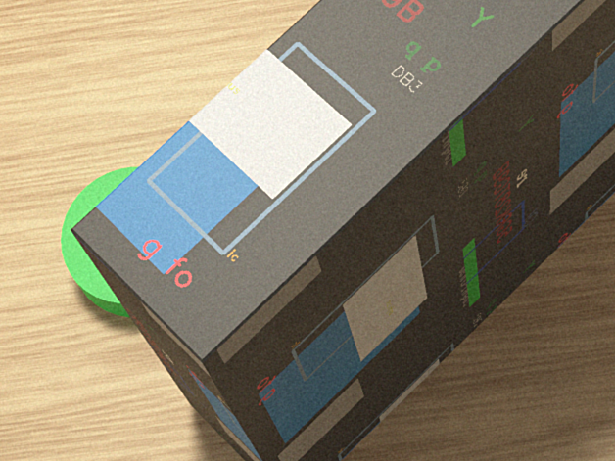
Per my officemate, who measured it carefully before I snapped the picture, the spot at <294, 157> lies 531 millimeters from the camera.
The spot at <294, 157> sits 531 millimeters from the camera.
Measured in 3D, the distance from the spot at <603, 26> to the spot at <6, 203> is 301 millimeters.
